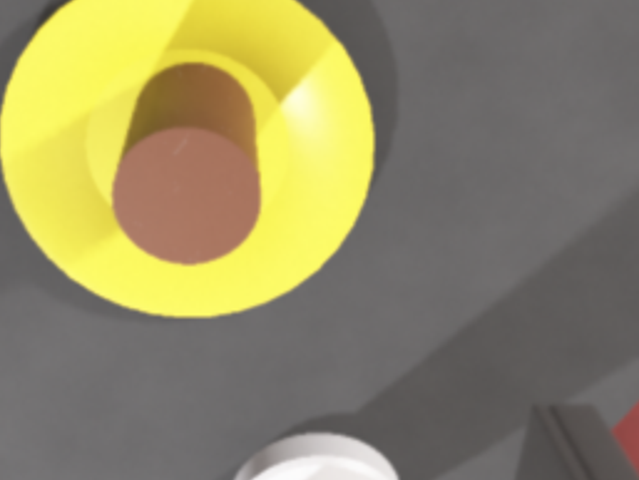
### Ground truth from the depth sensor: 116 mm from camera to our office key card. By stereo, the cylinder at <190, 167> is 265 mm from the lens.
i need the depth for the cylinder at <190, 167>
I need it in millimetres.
265

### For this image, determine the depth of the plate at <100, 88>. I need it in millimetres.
322

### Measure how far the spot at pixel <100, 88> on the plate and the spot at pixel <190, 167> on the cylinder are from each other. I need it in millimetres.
80

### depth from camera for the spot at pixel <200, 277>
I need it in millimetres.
357

